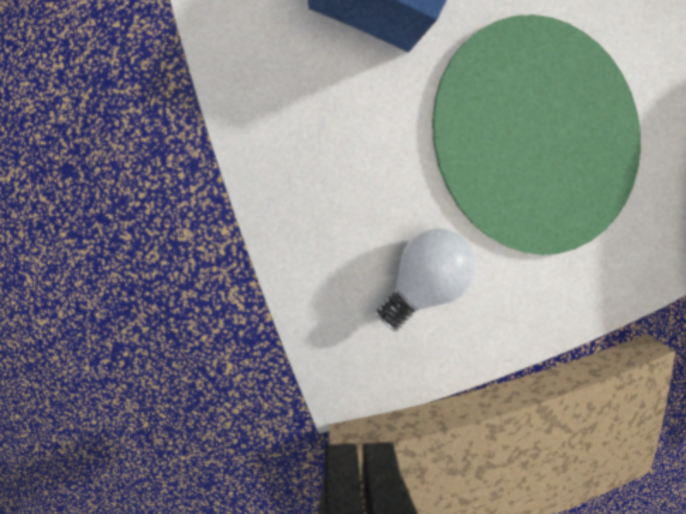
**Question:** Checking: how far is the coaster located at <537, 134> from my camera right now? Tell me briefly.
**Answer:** I'd say 150 mm.

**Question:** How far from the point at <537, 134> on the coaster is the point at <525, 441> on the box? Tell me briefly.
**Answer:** About 128 mm, straight-line.

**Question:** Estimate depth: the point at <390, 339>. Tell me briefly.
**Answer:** 170 mm, roughly.

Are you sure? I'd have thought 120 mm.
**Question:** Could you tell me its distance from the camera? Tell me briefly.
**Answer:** 170 mm.

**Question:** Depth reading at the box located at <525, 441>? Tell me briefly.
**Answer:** Estimated at 159 mm.

